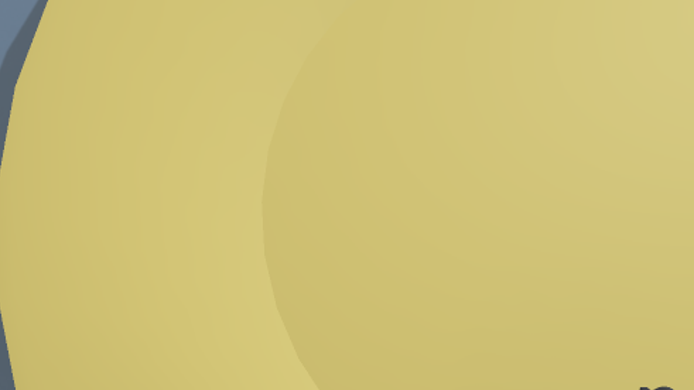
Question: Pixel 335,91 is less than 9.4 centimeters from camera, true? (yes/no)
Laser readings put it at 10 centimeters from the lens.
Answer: No.

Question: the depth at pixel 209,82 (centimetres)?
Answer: 9.4 centimeters from the camera.

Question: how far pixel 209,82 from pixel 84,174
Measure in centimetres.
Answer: Straight line: 2.6 centimeters.

